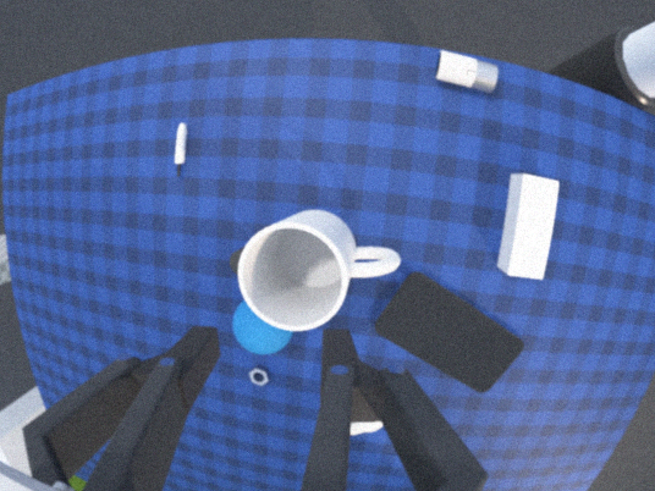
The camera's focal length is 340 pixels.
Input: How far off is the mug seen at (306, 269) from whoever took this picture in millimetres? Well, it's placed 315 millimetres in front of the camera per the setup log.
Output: That's 315 millimetres.
